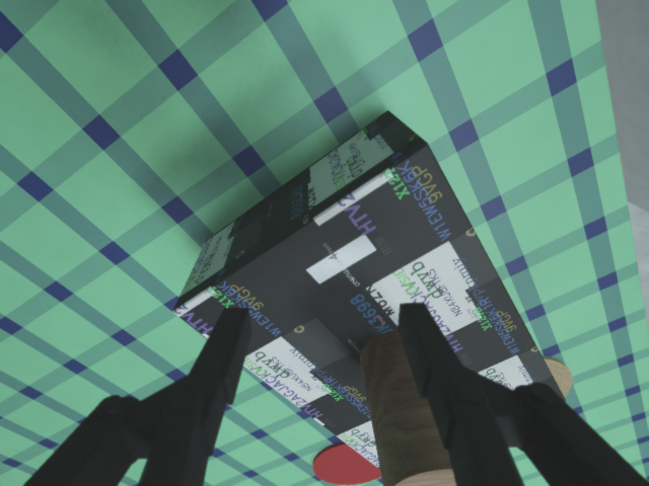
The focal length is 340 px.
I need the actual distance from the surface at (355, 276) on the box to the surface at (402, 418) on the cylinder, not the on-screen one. 2.5 inches
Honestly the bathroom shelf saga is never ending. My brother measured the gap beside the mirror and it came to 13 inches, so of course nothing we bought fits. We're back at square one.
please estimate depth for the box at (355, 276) 6.4 inches
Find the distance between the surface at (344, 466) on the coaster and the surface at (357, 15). 16.8 inches
